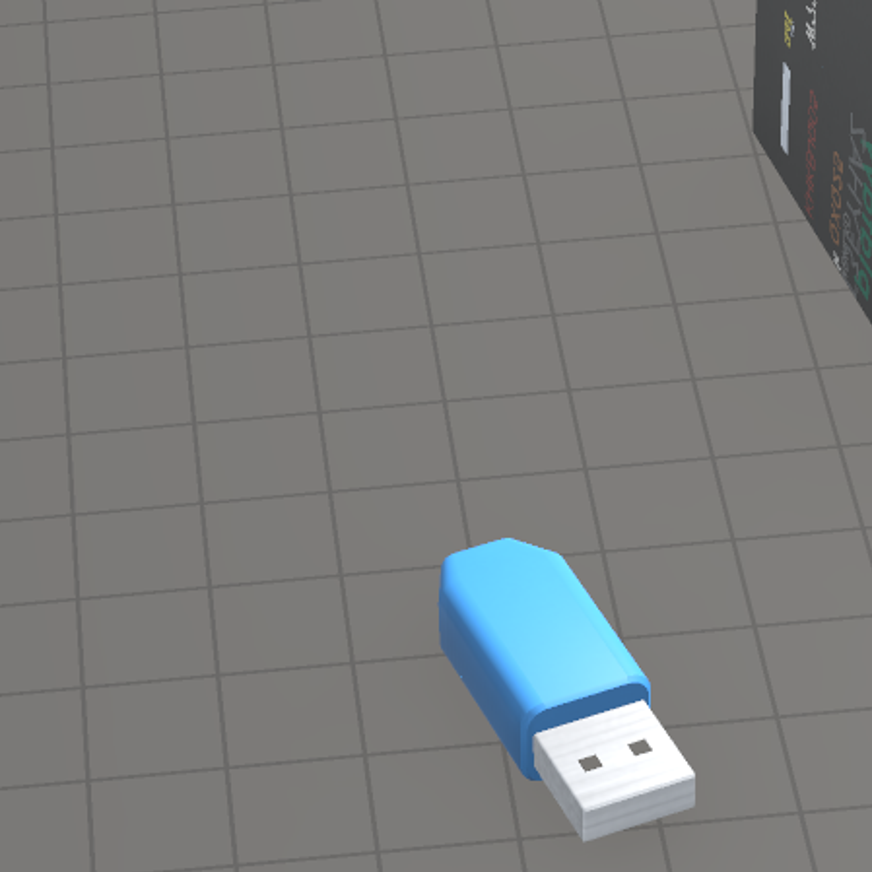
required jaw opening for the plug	0.6 in.
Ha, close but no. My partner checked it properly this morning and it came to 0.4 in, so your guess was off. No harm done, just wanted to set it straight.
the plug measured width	0.4 in.
